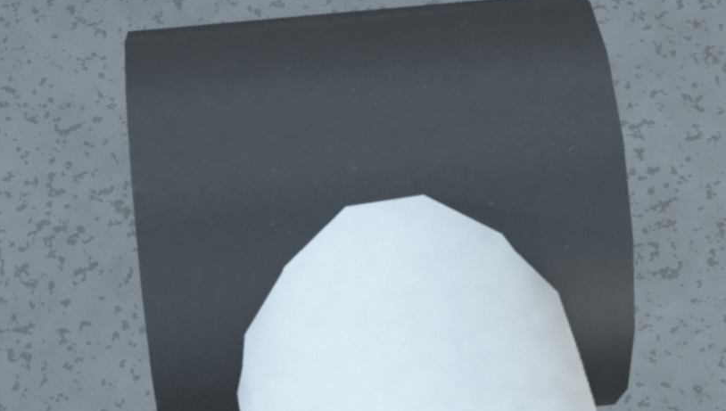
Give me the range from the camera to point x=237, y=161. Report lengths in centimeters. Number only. 52.8
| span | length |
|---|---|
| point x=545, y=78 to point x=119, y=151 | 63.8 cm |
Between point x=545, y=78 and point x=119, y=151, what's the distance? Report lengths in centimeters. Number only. 63.8
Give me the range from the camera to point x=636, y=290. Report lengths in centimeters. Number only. 116
